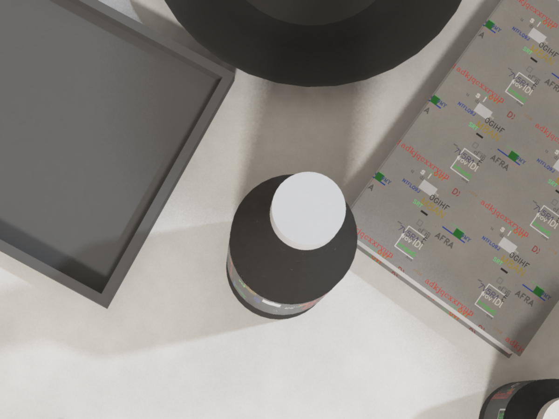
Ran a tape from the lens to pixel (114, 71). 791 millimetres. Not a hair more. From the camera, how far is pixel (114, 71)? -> 791 millimetres
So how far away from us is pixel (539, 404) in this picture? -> approximately 688 millimetres
